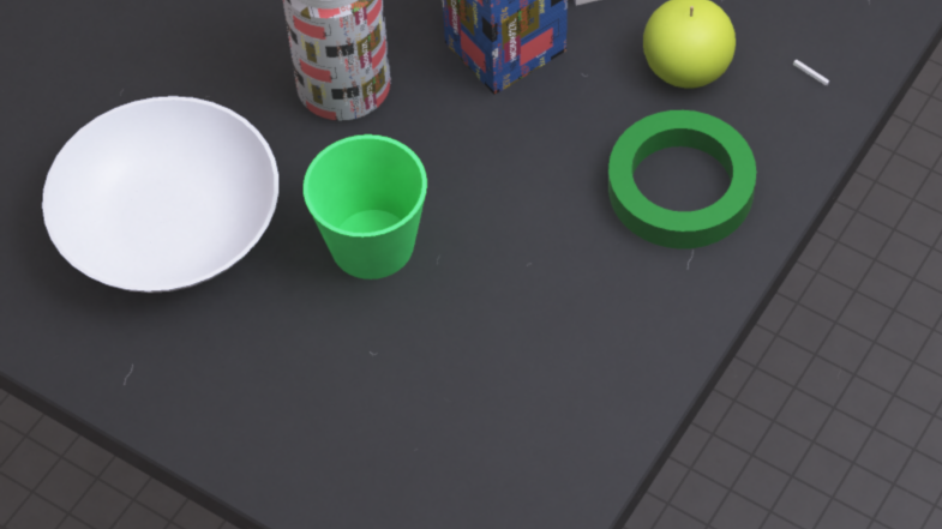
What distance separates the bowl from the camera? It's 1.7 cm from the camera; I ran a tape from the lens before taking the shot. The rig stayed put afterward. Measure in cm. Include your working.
1.7 cm can't be right, so I'll go by the picture.
Physical span ~ 17.0 cm
Endpoints: (43, 194), (277, 194)
Span in pixels = 277 - 43 = 234 px
Focal length ~ 2260 px
Distance from the camera = focal length * physical span / span in pixels = 2260 * 17.0 / 234 = 164.2 cm
